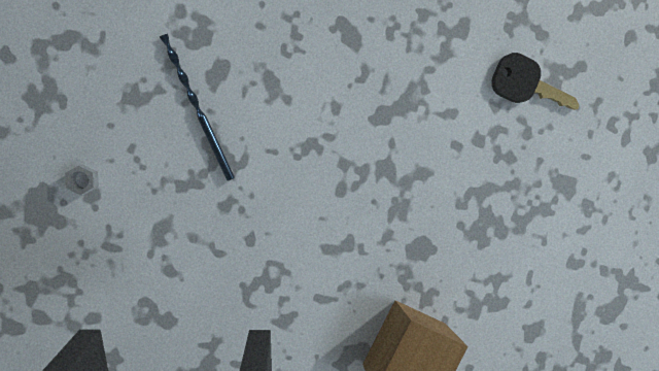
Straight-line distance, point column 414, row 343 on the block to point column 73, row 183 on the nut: 14.2 cm.
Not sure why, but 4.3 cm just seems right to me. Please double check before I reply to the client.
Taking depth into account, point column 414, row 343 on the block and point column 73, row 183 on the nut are 14.2 cm apart.
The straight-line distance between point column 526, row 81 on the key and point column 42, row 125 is 19.2 cm.
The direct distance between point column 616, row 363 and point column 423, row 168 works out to 13.2 cm.
